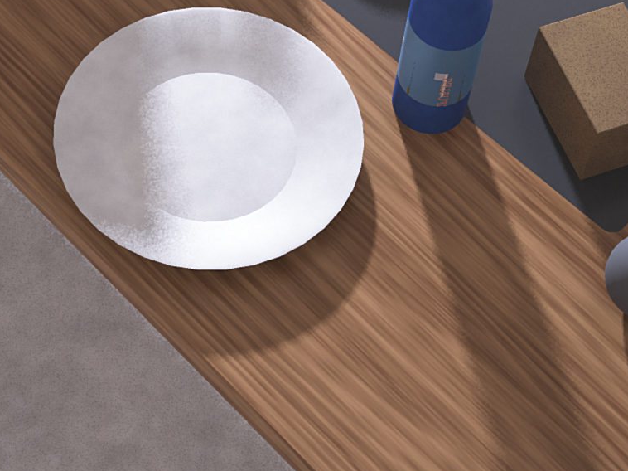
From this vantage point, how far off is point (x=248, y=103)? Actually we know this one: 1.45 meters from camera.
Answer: 1.45 meters
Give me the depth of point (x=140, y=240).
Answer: 1.37 meters
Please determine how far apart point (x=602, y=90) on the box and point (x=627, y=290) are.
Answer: 0.16 meters
